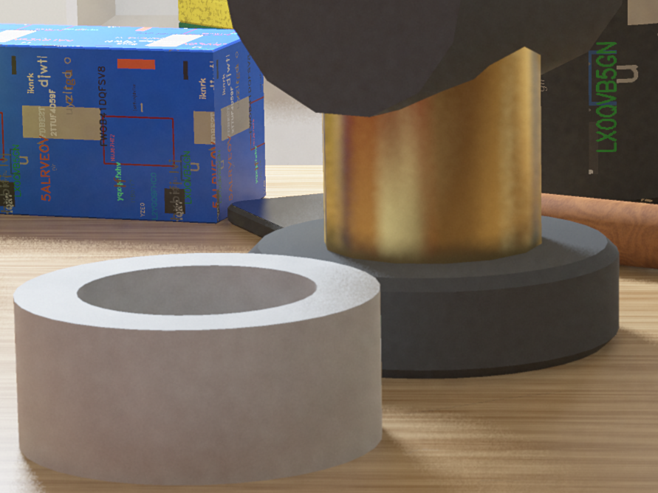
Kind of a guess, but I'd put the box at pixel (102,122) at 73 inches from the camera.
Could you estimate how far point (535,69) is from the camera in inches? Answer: 46.4
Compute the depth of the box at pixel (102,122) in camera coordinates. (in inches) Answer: 56.4
